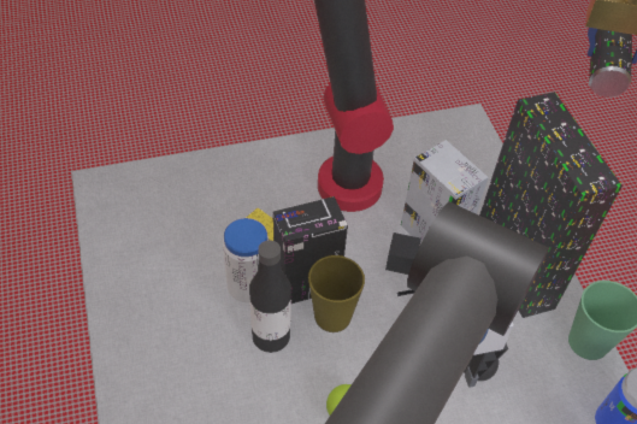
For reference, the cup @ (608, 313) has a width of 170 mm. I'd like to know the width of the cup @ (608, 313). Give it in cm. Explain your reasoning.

True size ~ 17.0 cm (given)
There's nothing to calculate: the width is 17.0 cm.
